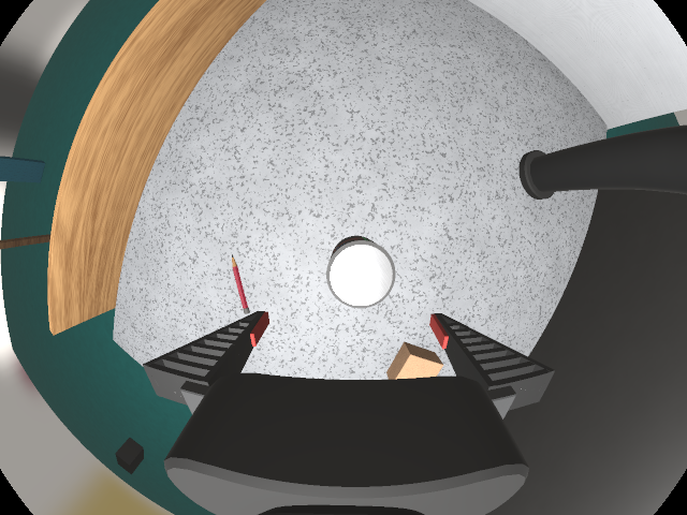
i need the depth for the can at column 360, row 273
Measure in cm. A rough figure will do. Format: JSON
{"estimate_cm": 26}
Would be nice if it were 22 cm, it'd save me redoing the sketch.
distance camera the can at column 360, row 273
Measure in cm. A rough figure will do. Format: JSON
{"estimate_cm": 26}
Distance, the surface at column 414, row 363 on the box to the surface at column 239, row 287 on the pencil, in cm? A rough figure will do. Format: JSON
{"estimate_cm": 29}
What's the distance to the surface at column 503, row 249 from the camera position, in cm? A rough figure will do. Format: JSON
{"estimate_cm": 37}
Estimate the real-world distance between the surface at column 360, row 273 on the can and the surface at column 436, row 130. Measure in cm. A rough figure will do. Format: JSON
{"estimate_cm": 26}
